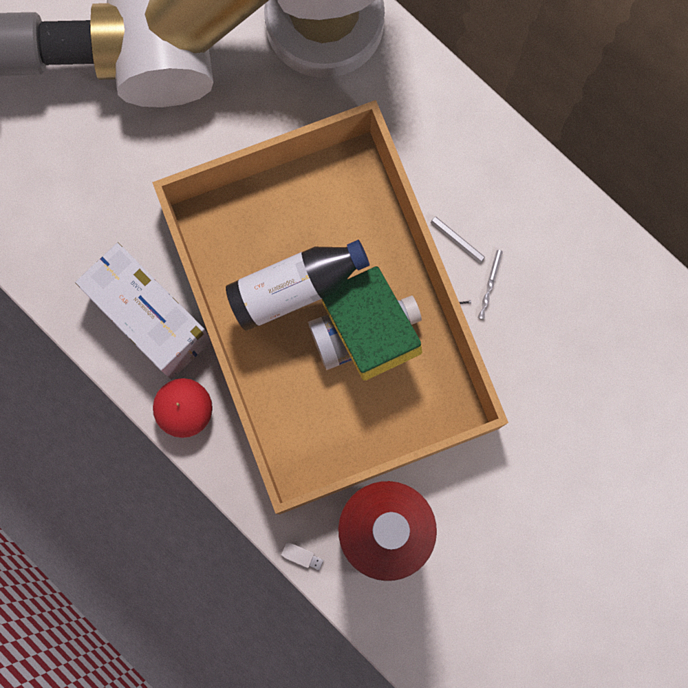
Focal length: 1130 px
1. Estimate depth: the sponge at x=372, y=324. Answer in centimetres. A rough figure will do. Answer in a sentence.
The depth of the sponge at x=372, y=324 is 118cm.
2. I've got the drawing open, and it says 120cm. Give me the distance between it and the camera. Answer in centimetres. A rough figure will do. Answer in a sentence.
The sponge at x=372, y=324 sits 120cm from the camera.
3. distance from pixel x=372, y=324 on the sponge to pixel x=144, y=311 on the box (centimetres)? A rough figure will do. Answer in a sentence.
Between pixel x=372, y=324 on the sponge and pixel x=144, y=311 on the box, the distance is 25cm.
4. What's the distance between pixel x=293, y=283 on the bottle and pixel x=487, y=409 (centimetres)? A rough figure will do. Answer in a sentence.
The direct distance between pixel x=293, y=283 on the bottle and pixel x=487, y=409 works out to 26cm.
